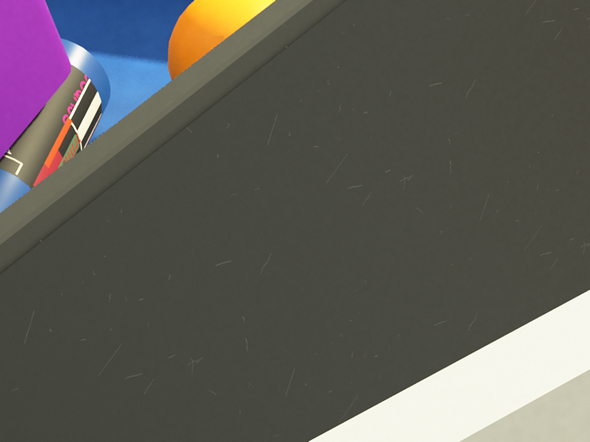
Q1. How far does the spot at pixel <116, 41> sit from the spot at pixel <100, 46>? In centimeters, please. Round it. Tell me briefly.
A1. Somewhere around 1 cm.

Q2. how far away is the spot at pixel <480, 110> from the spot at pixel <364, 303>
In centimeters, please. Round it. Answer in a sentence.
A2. I get 7 cm.

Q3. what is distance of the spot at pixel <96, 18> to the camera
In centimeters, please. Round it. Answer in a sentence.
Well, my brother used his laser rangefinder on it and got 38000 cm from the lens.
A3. 38000 cm can't be right. It looks like about 155 cm.

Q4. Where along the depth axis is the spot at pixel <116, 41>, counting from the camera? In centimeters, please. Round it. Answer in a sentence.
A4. It's roughly 153 cm from the lens.

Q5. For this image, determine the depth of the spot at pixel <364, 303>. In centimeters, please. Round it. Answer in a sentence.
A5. It's roughly 82 cm from the lens.

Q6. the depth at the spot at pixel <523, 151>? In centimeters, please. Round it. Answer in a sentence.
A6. It's about 86 cm away.

